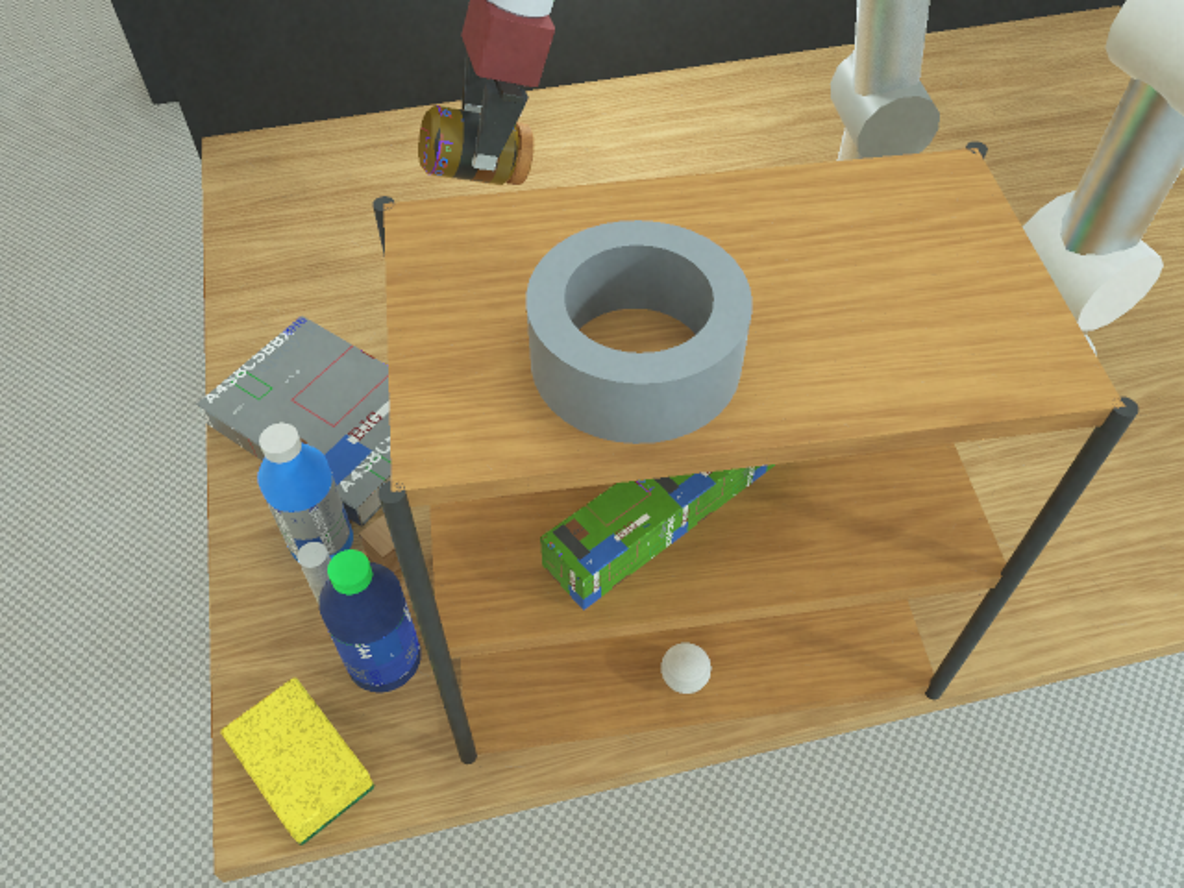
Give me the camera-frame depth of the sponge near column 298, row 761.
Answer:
about 0.776 meters
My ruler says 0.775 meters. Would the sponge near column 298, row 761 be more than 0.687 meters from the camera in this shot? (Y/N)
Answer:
Y
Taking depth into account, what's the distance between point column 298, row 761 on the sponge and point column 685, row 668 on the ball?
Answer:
about 0.304 meters
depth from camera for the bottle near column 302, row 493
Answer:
about 0.824 meters
